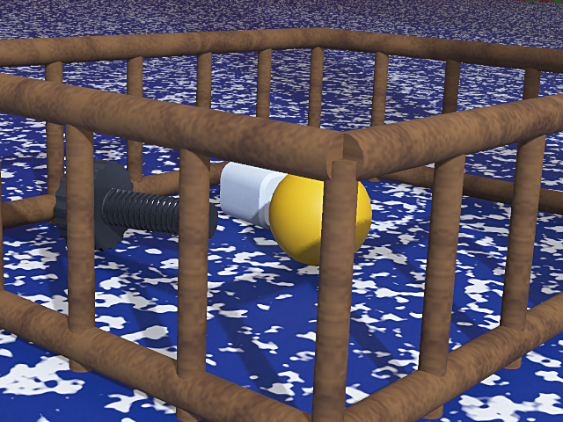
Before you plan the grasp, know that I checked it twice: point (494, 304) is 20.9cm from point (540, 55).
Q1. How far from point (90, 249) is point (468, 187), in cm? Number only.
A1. 35

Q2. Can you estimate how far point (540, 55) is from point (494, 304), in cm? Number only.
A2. 20.9

